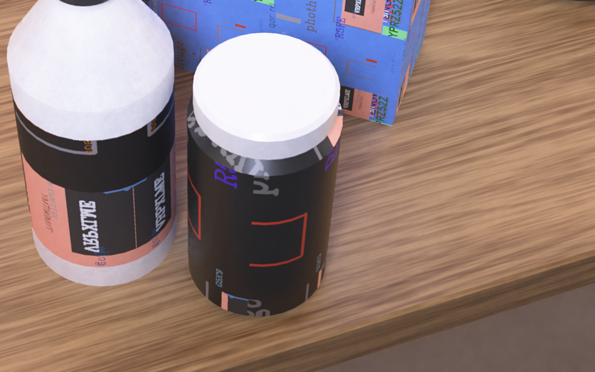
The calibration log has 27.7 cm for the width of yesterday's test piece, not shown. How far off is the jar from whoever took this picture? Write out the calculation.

Real size ≈ 6.2 cm
Edge pixels: (187, 174), (336, 174)
Apparent size = 336 - 187 = 149 px
Focal length ≈ 1450 px
Depth = focal length * real size / apparent size = 1450 * 6.2 / 149 = 60.3 cm
